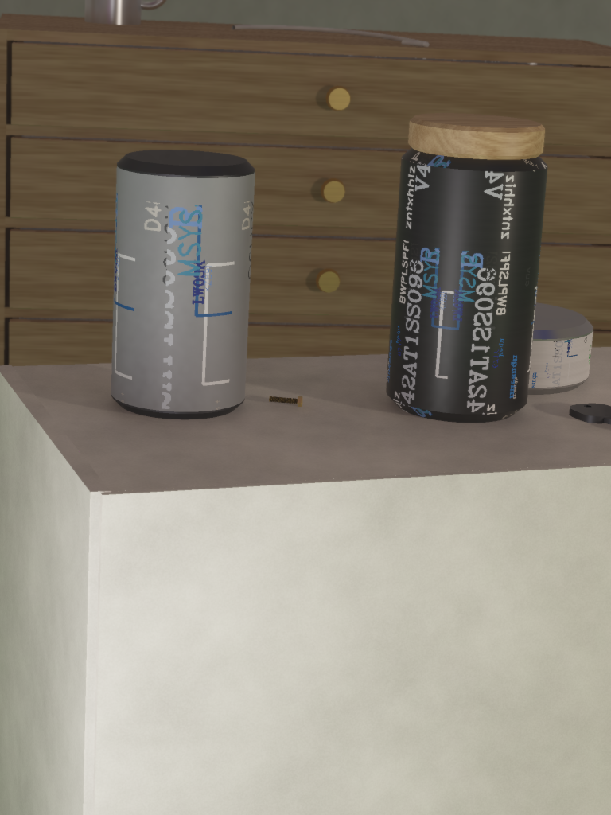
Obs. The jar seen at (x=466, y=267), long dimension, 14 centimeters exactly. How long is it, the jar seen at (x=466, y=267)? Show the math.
Real size = 14.0 cm, as given
Answer: 14.0 cm
